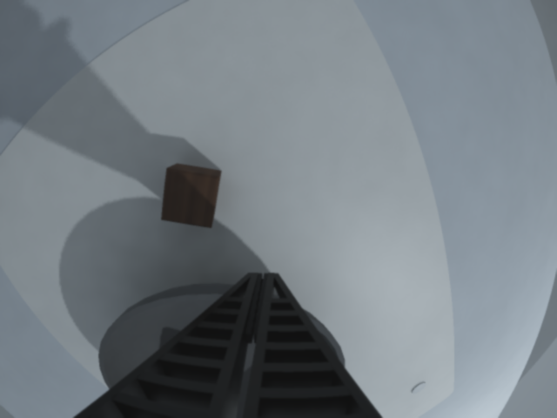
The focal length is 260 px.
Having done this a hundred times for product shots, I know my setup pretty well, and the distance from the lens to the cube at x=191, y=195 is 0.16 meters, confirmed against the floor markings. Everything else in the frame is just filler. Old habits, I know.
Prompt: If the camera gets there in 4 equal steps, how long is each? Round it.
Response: 0.04 meters.

